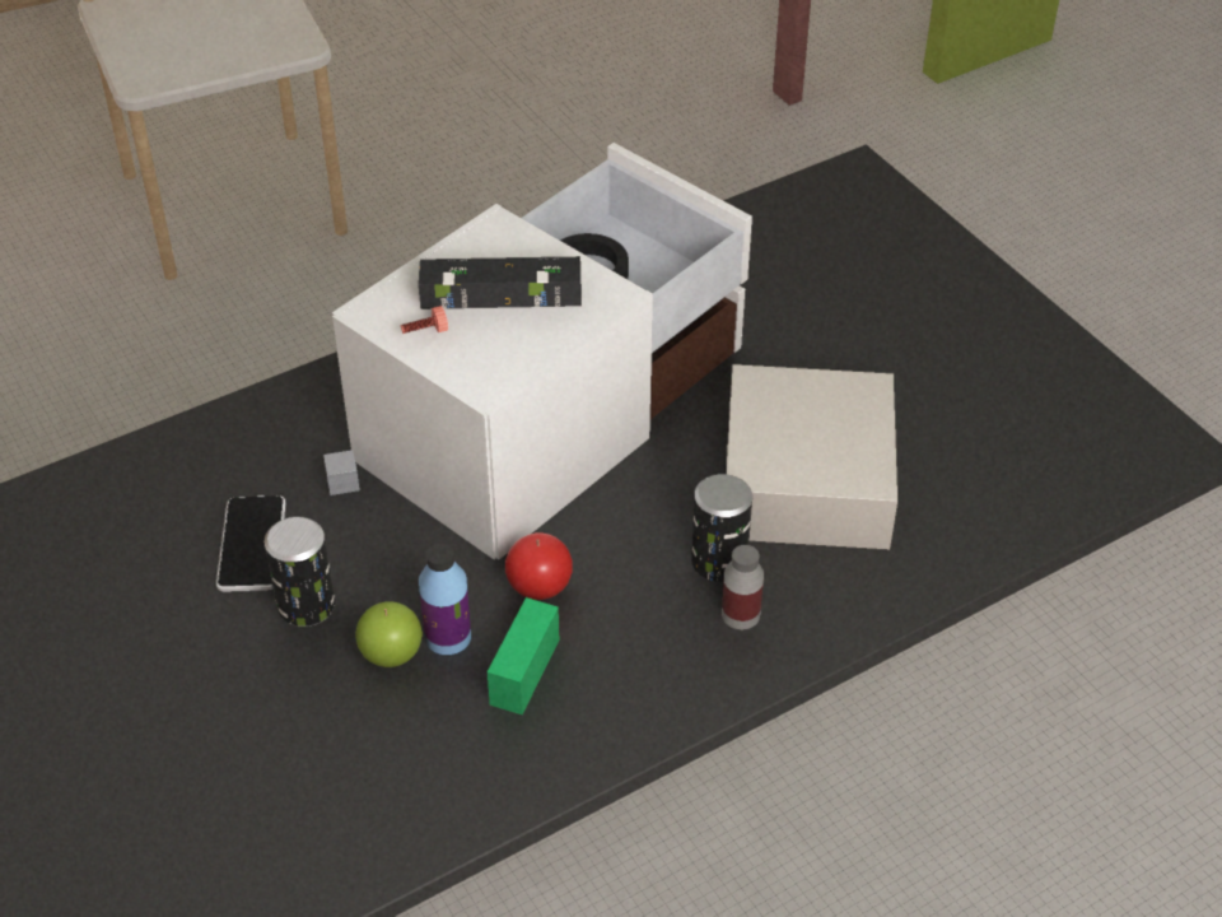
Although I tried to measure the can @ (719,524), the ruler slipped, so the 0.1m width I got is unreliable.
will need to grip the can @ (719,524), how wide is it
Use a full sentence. For the can @ (719,524), the width is 0.06m.
